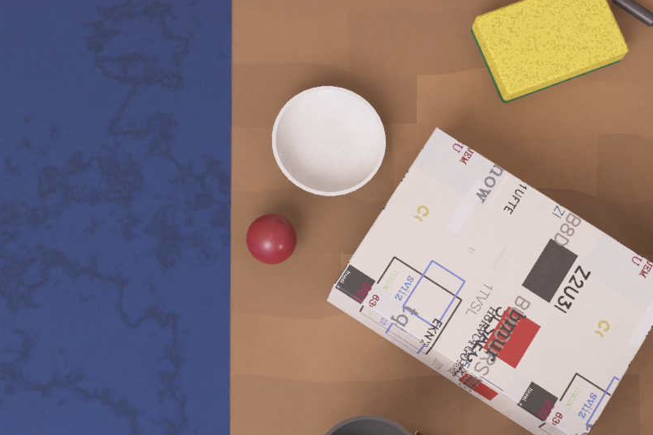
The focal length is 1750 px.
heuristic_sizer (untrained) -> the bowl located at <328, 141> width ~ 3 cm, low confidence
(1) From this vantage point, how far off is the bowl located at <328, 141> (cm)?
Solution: About 140 cm.
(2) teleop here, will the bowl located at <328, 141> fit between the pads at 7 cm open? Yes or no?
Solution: No
